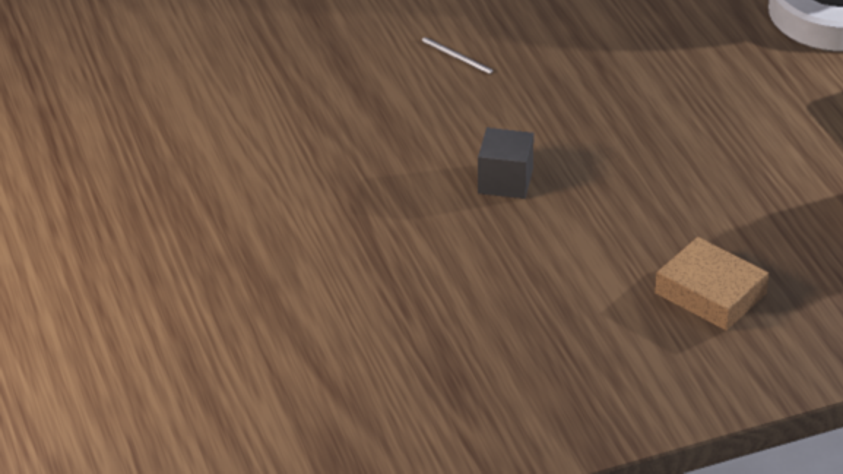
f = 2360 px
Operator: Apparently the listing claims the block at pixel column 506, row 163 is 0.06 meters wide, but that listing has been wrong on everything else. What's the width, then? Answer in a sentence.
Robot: The width of the block at pixel column 506, row 163 is 0.05 meters.
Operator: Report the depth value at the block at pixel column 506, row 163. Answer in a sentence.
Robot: The range from the camera to the block at pixel column 506, row 163 is 2.03 meters.
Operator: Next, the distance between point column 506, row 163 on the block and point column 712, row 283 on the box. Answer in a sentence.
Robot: The straight-line distance between point column 506, row 163 on the block and point column 712, row 283 on the box is 0.22 meters.
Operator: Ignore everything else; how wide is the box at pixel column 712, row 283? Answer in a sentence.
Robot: The true width of the box at pixel column 712, row 283 is 0.08 meters.
